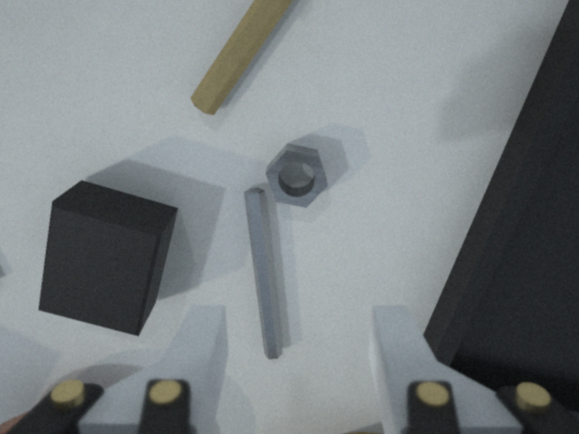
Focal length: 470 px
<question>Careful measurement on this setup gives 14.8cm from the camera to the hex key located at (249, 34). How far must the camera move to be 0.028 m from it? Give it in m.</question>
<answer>0.12 m</answer>
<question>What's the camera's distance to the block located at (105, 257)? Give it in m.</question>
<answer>0.161 m</answer>
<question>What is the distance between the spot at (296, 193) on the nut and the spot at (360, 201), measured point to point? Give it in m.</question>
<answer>0.026 m</answer>
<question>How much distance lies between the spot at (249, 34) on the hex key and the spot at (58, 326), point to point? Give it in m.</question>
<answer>0.147 m</answer>
